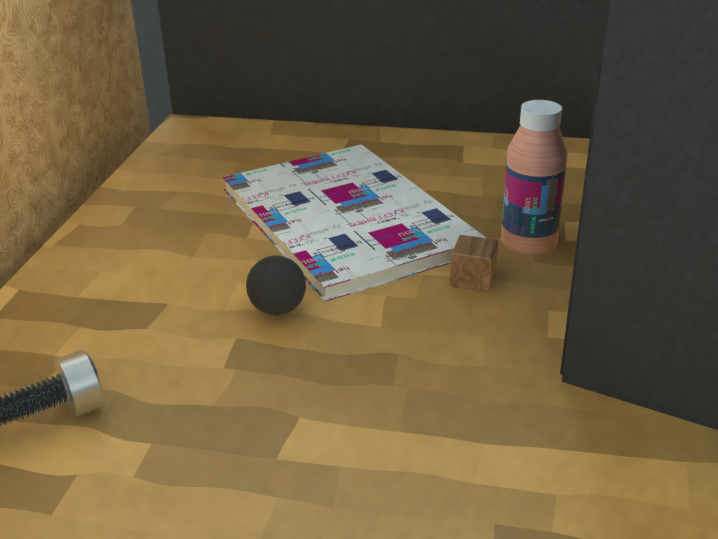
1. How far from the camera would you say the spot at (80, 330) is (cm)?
63.6
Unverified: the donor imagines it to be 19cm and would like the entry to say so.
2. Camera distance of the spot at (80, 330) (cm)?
63.6
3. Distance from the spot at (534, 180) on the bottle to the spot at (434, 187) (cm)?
15.1
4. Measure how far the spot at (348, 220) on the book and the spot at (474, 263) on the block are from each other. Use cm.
13
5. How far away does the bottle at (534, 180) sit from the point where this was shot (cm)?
67.9
